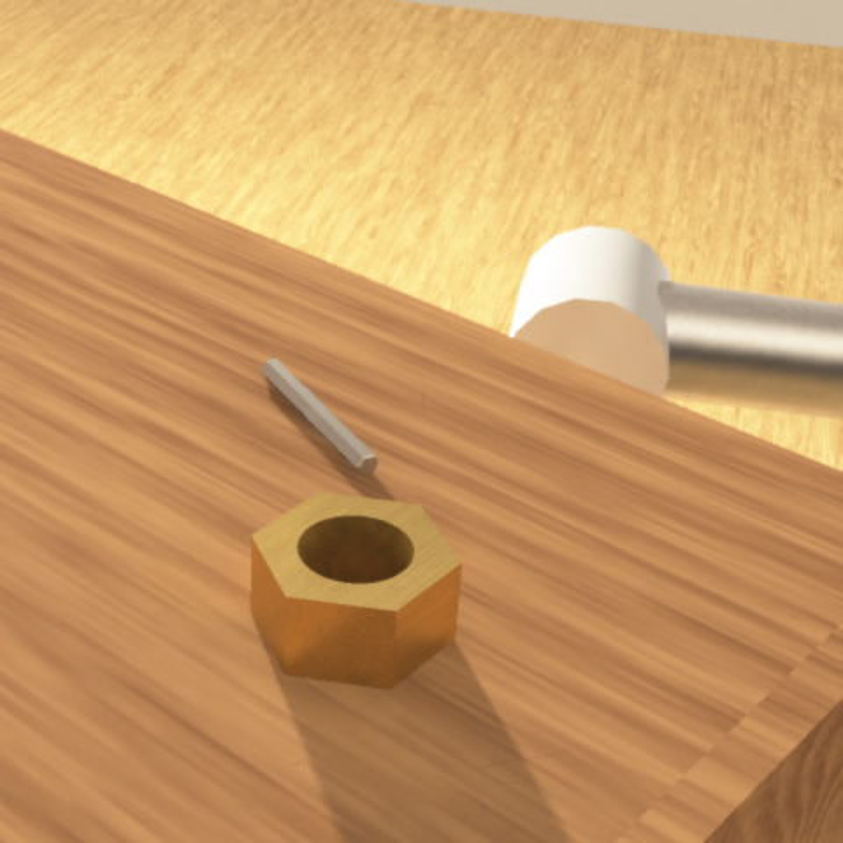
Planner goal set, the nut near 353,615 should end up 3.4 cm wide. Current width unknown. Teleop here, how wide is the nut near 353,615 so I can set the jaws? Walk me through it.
Depth ≈ 28.5 cm
Edges: (252, 578), (457, 603)
Size in the image = √((457 - 252)² + (603 - 578)²) = 207 px
Focal length ≈ 1640 px
True size = depth · size in the image / focal length = 28.5 · 207 / 1640 = 3.6 cm
